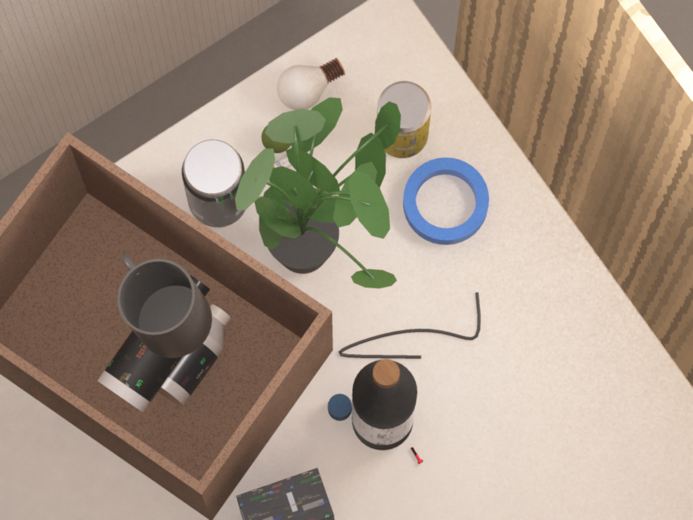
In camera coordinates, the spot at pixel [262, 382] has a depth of 3.15 m.
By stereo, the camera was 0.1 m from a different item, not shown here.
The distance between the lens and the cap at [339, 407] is 3.11 m.
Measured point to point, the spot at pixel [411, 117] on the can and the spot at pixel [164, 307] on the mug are 0.38 m apart.
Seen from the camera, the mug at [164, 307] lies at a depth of 3.03 m.
